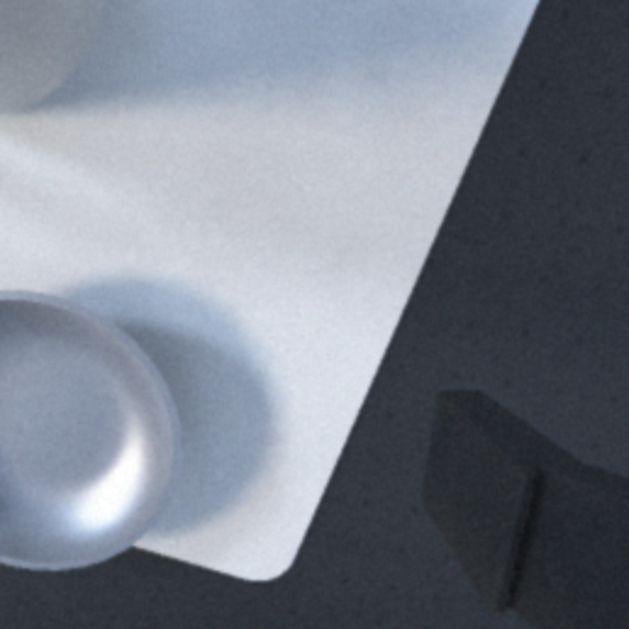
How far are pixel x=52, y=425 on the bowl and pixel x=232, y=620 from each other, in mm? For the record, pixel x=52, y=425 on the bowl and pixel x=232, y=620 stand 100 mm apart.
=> 100 mm.
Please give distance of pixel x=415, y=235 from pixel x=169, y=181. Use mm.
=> 72 mm.
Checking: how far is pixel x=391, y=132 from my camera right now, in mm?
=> 170 mm.
